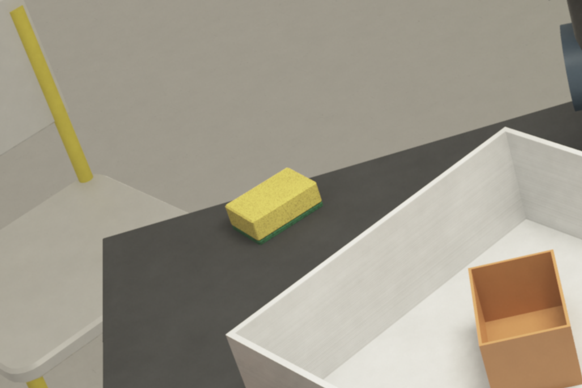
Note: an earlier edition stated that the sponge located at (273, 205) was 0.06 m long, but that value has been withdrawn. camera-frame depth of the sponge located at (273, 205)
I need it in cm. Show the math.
Physical size ≈ 11.0 cm
Opposite edges: (235, 230), (314, 181)
Size in the image = √((314 - 235)² + (230 - 181)²) = 93 px
Focal length ≈ 1610 px
Depth = focal length × physical size / size in the image = 1610 × 11.0 / 93 = 190.4 cm
